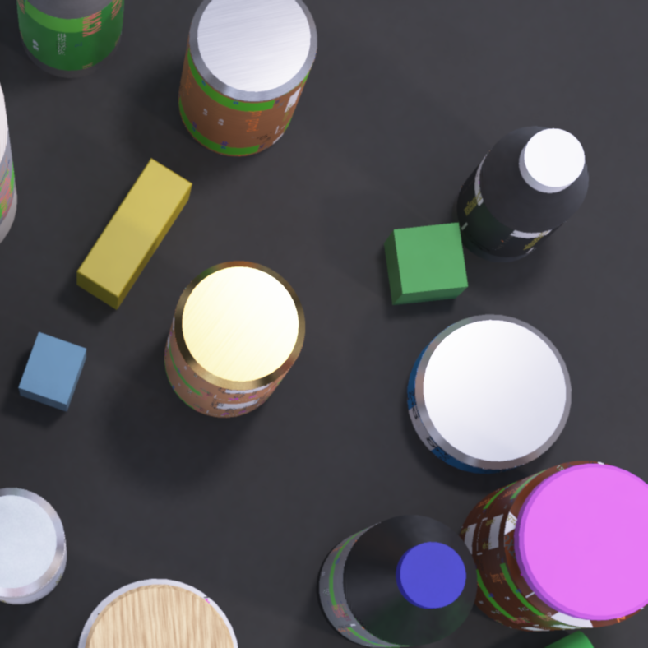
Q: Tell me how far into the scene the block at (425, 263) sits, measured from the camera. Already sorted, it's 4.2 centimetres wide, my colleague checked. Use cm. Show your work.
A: Actual span ≈ 4.2 cm, as given
Edge pixels: (387, 269), (463, 258)
Span in pixels = √((463 − 387)² + (269 − 258)²) = 77 px
Focal length ≈ 2000 px
Depth = focal length × actual span / span in pixels = 2000 × 4.2 / 77 = 109.1 cm
